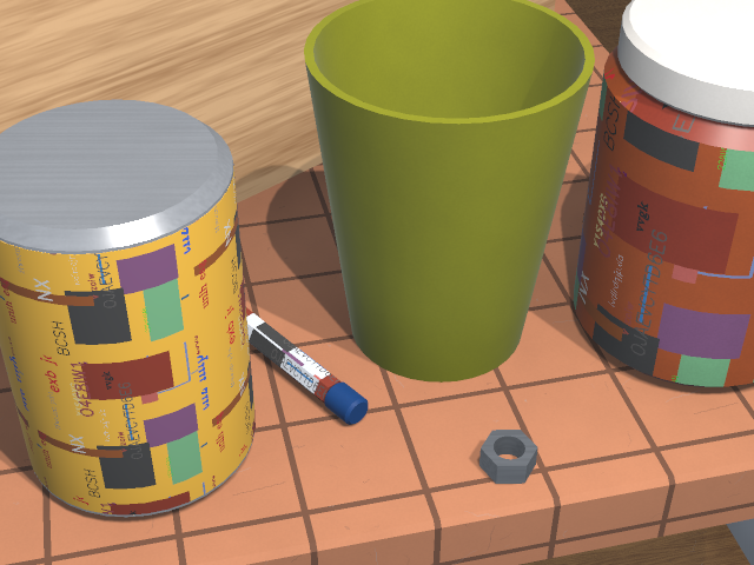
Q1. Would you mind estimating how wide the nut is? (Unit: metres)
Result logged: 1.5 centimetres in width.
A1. 0.015 m

